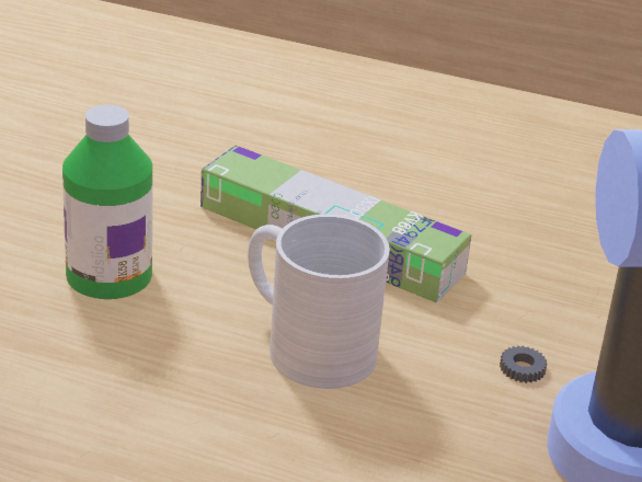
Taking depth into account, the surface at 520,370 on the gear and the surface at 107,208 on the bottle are 30.4 centimeters apart.
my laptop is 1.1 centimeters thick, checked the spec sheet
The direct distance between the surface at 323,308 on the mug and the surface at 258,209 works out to 19.8 centimeters.
